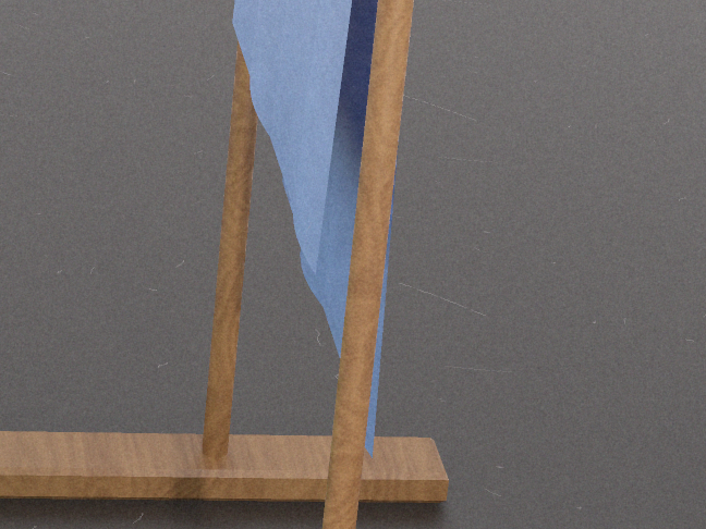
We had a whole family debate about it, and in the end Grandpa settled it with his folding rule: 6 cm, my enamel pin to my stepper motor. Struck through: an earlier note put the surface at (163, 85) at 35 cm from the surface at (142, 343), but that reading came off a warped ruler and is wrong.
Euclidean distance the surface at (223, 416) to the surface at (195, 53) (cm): 43
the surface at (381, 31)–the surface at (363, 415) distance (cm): 11
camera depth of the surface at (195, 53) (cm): 148
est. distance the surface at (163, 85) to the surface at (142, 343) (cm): 27
